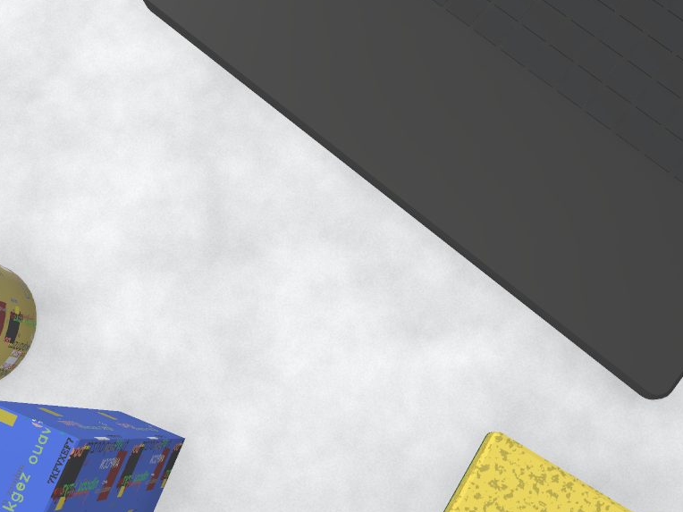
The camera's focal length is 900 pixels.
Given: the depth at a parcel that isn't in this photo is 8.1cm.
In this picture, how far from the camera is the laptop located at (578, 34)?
48.1cm, roughly.

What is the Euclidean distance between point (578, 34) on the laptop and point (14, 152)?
Looks like 31.5cm.

